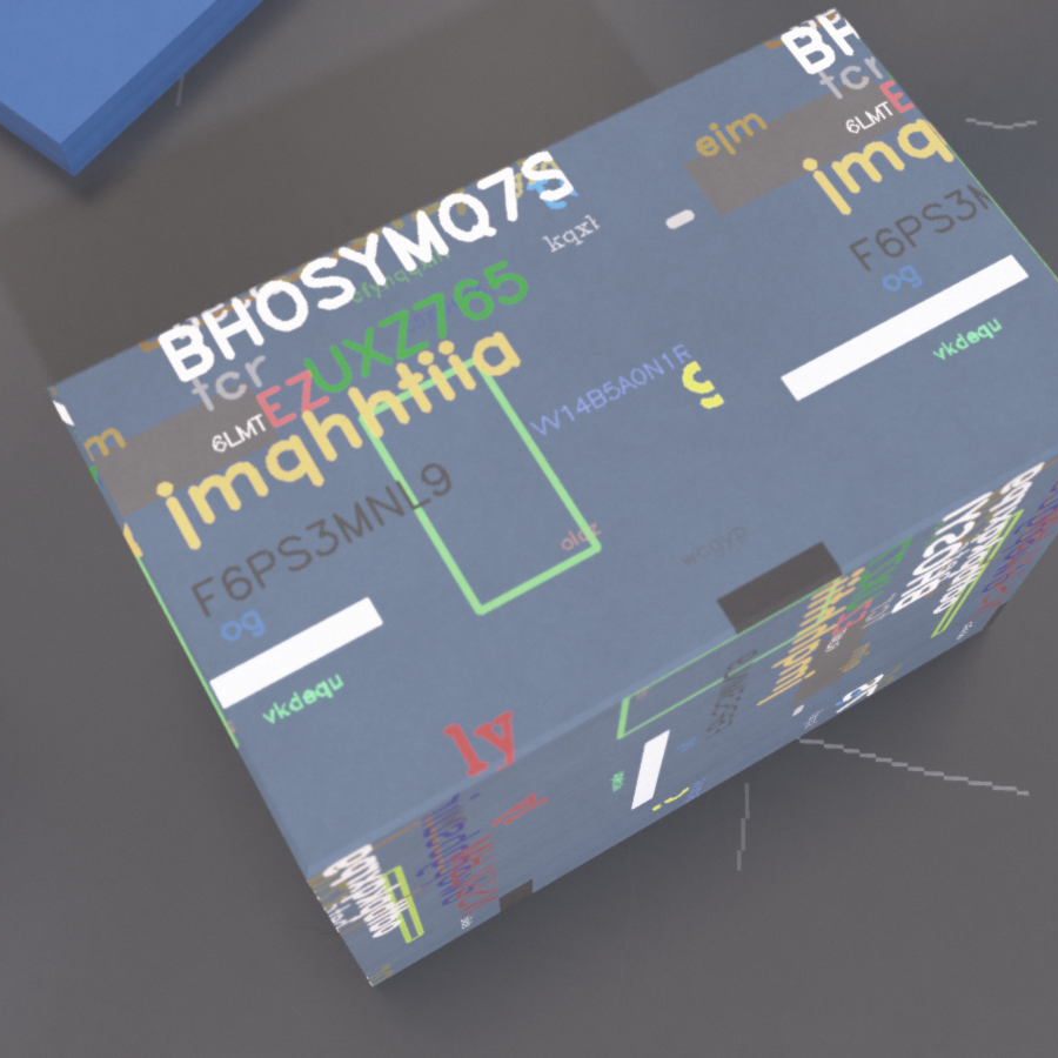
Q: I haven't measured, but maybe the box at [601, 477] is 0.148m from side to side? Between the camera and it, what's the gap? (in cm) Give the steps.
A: Real size ≈ 11.1 cm
Endpoints: (206, 688), (1033, 251)
Size in pixels = √((1033 − 206)² + (688 − 251)²) = 935 px
Focal length ≈ 1680 px
Depth = focal length × real size ÷ size in pixels = 1680 × 11.1 ÷ 935 = 19.9 cm
